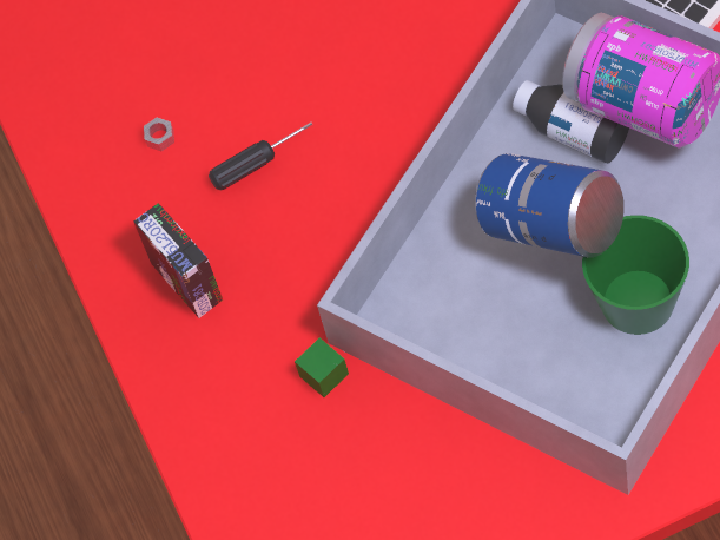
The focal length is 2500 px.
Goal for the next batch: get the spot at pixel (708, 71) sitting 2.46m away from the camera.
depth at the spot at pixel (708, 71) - 2.15m
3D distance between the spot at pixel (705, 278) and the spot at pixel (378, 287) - 0.29m
